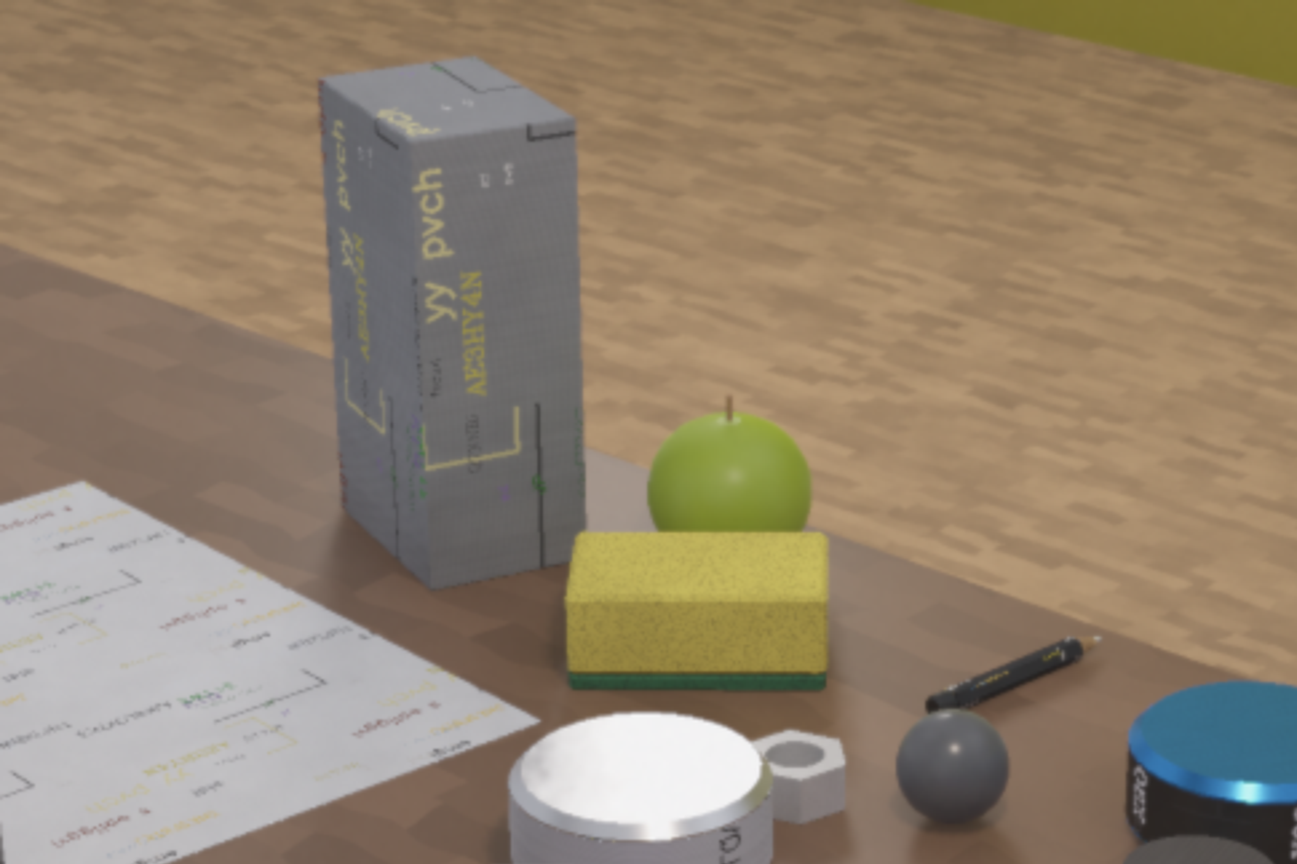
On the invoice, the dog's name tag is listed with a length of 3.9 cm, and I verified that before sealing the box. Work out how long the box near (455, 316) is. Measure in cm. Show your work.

Depth ≈ 138.8 cm
Edges: (444, 61), (473, 582)
Span in the image = √((473 − 444)² + (582 − 61)²) = 522 px
Focal length ≈ 3650 px
Physical span = depth × span in the image ÷ focal length = 138.8 × 522 ÷ 3650 = 19.9 cm
